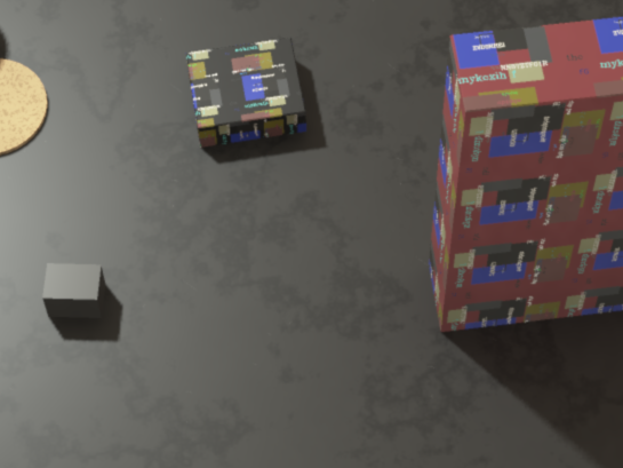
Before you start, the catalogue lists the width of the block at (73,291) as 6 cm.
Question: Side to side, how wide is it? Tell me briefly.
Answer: The answer is 6 cm.

